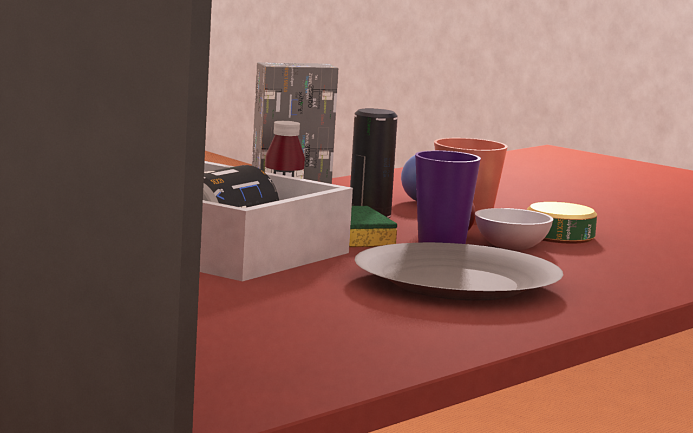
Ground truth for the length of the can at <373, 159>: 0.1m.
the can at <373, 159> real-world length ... 0.1m.
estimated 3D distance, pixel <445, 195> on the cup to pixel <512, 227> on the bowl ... 0.08m.
